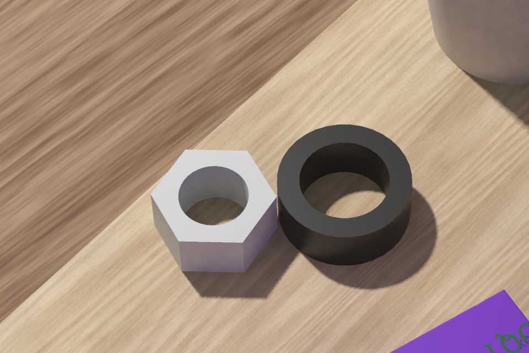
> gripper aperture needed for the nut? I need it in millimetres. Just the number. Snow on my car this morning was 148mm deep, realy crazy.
44
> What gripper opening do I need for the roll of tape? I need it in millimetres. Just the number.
47
